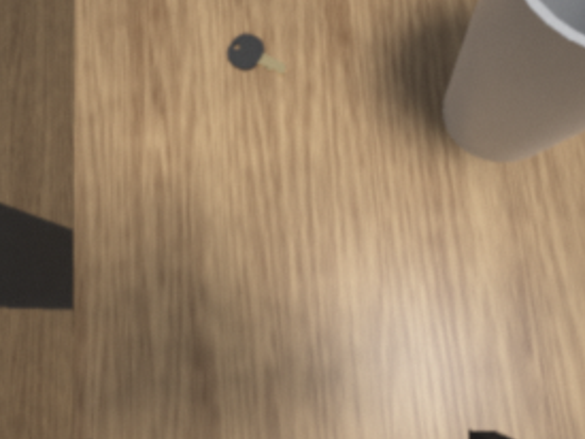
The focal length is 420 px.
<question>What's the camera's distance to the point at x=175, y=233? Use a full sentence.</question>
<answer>The point at x=175, y=233 has a depth from the camera of 25 cm.</answer>
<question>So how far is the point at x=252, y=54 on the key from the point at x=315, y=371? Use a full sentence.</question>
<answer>As the crow flies, the point at x=252, y=54 on the key to the point at x=315, y=371 is 19.6 cm.</answer>
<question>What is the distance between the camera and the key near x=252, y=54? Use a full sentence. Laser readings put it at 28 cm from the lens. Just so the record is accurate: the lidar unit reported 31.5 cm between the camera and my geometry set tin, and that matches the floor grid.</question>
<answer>Relative to the camera, the key near x=252, y=54 sits at a depth of 28 cm.</answer>
